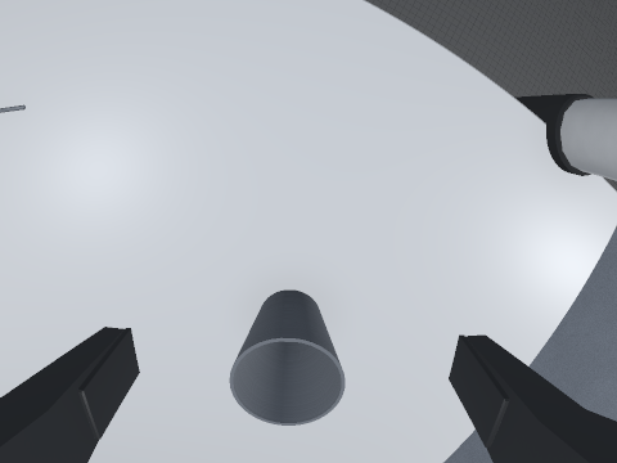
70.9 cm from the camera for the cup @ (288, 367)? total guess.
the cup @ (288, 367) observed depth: 35.7 cm
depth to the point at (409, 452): 45.6 cm
